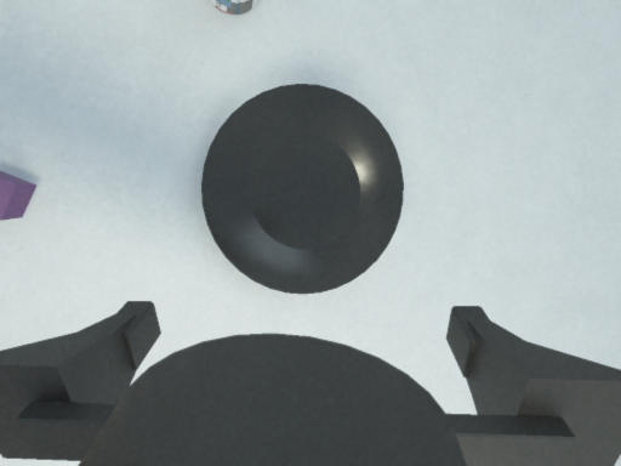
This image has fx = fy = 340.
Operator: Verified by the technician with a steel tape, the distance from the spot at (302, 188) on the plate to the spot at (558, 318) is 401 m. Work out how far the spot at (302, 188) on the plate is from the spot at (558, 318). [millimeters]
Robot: About 401 mm, going by the photo. Is 401 m a typo?
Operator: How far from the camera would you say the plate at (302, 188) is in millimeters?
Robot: 345 mm
